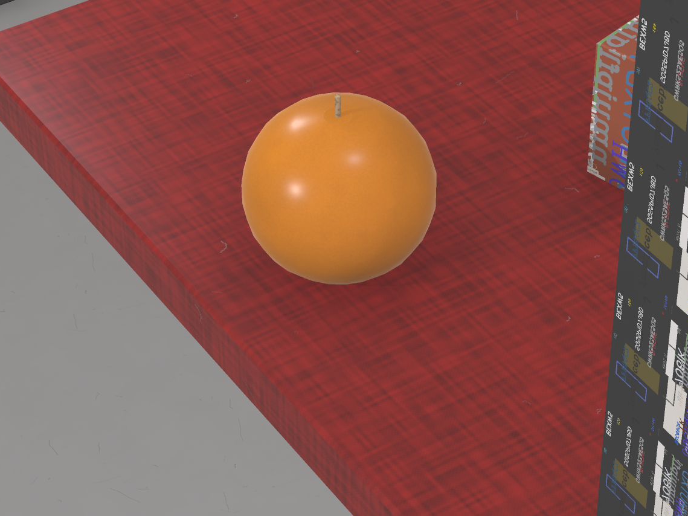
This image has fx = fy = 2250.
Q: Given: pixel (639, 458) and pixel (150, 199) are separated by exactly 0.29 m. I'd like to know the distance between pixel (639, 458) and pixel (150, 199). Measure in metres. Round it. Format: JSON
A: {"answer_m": 0.29}
